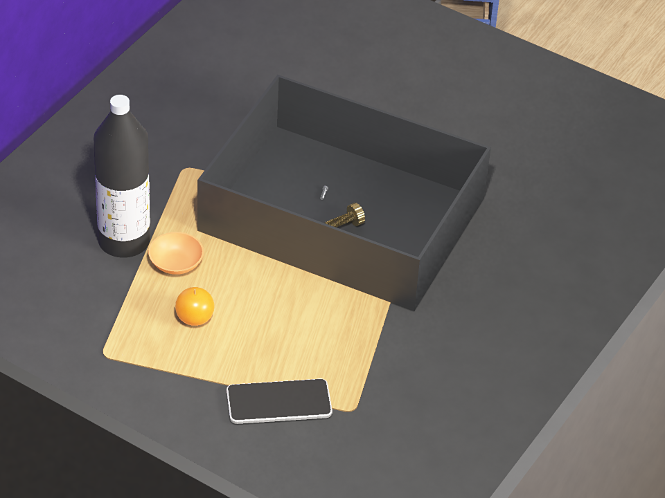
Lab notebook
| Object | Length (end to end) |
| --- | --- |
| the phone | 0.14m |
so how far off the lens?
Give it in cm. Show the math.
True size ≈ 14.0 cm (as stated)
Edges: (228, 404), (329, 397)
Apparent size = √((329 − 228)² + (404 − 397)²) = 101 px
Focal length ≈ 2180 px
Depth = focal length × true size ÷ apparent size = 2180 × 14.0 ÷ 101 = 302.2 cm
